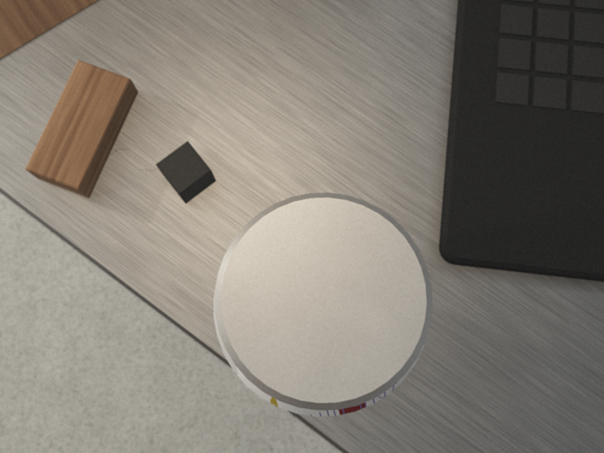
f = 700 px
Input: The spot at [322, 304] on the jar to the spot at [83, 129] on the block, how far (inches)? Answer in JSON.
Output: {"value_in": 8}
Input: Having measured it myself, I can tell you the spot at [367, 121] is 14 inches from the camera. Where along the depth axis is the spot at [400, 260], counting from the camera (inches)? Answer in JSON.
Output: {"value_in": 7.4}
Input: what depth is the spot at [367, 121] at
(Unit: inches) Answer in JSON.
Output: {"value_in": 14}
